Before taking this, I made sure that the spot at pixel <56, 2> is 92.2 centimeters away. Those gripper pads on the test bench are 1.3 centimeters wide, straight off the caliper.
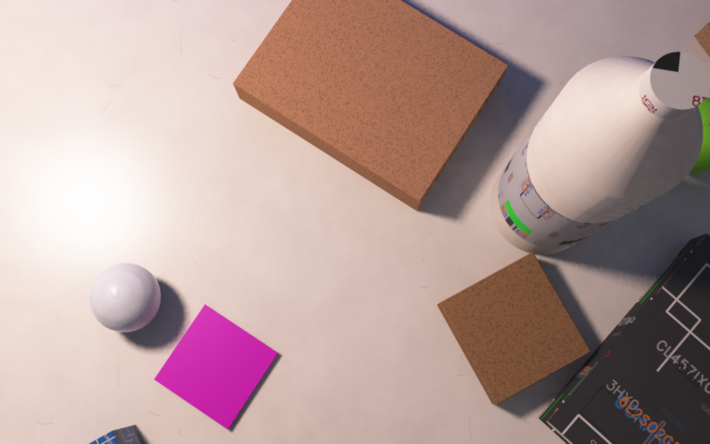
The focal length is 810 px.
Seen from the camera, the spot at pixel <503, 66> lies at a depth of 85.3 centimeters.
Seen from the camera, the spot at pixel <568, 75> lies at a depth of 90.5 centimeters.
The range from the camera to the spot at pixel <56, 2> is 92.2 centimeters.
